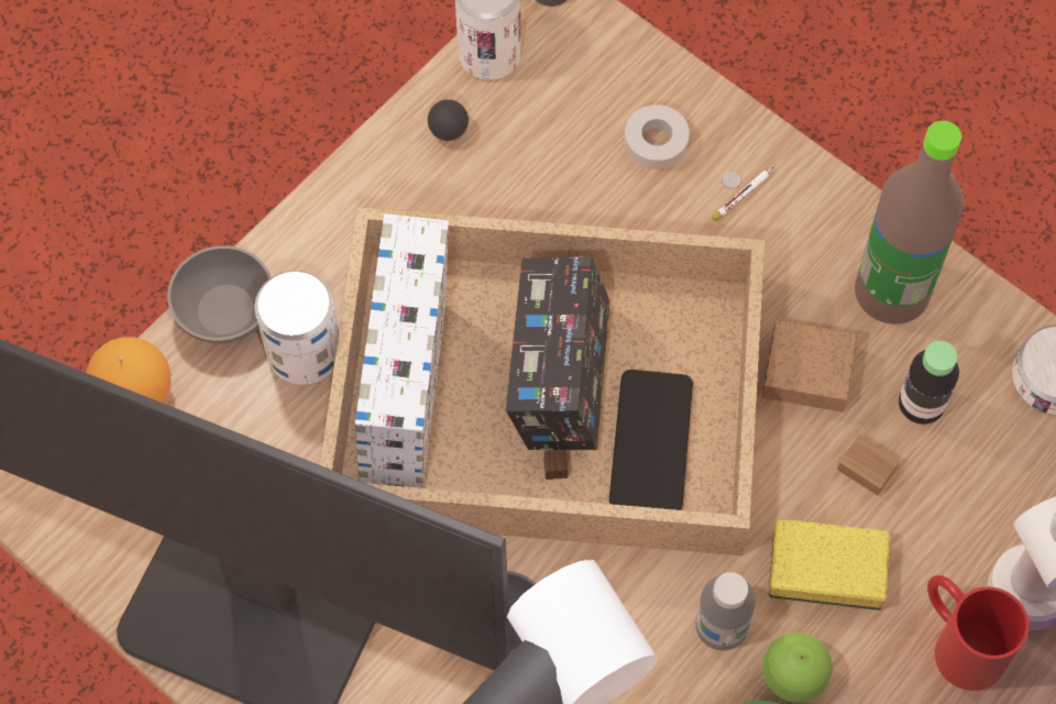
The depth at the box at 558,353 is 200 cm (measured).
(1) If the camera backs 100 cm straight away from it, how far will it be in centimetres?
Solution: 300
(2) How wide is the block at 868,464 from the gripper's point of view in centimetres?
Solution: 5
